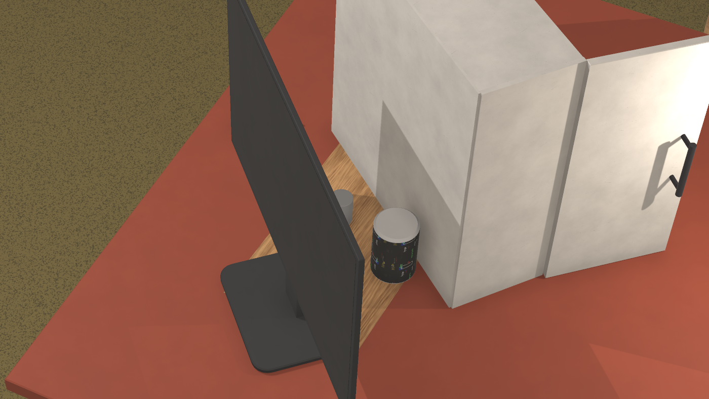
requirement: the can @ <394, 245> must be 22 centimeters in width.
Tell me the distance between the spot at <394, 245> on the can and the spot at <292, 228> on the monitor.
23 centimeters
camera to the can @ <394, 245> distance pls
235 centimeters
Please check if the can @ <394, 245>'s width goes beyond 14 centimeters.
no
